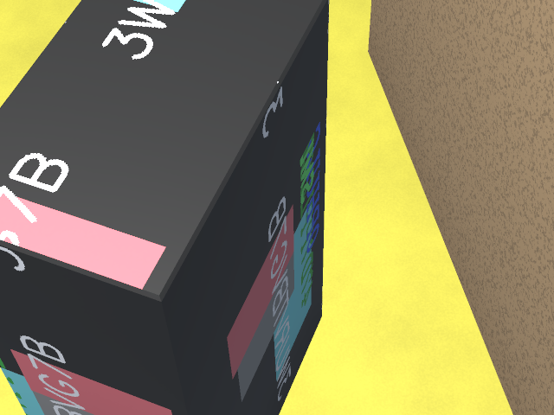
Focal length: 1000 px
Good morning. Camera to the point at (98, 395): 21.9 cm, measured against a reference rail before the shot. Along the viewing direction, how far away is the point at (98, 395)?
21.9 cm
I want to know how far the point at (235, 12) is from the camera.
21 cm
